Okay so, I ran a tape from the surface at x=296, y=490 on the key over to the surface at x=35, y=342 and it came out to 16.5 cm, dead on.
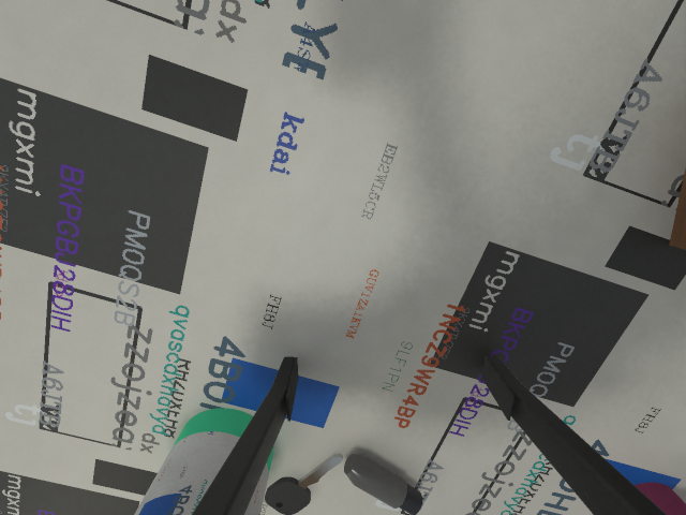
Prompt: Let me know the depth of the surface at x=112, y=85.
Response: Around 13.5 cm.

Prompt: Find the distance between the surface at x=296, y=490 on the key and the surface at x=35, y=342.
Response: 16.5 cm.

